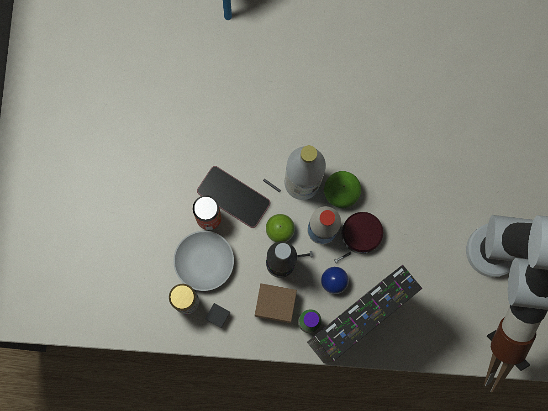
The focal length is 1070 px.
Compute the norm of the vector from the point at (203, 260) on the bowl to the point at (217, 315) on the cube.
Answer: 0.4 feet.
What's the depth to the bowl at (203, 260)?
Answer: 7.3 feet.
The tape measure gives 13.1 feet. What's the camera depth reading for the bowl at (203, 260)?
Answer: 13.1 feet.
